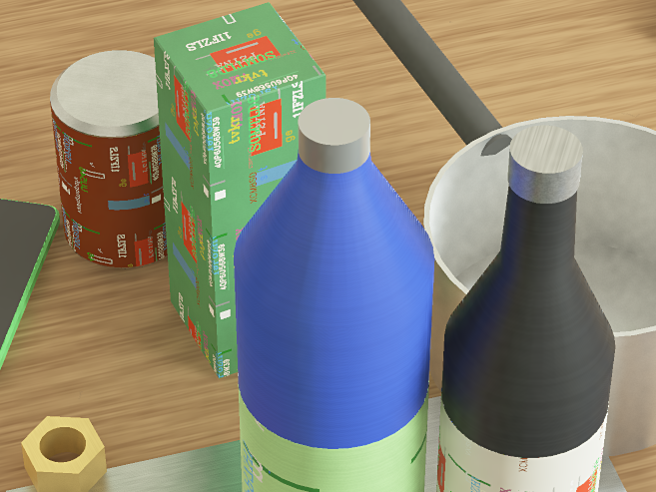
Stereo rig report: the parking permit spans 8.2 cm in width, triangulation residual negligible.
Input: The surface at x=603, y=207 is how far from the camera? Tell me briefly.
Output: I'd estimate 132.7 cm.
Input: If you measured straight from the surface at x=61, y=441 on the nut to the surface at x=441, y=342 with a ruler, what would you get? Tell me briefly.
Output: approx 21 cm
